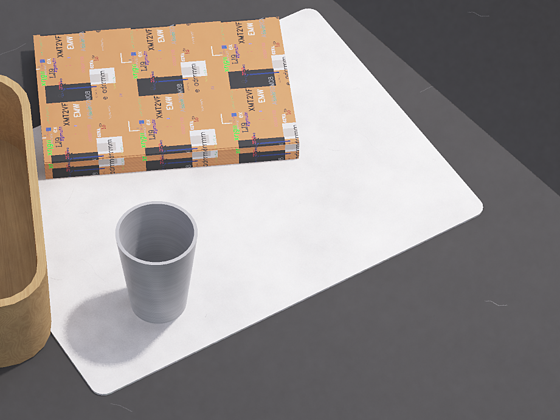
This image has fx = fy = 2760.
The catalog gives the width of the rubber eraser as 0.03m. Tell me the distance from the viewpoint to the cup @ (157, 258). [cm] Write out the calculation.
Physical size ≈ 10.7 cm
Endpoints: (142, 319), (161, 201)
Apparent size = √((161 − 142)² + (319 − 201)²) = 120 px
Depth = focal length × physical size / apparent size = 2760 × 10.7 / 120 = 246.1 cm
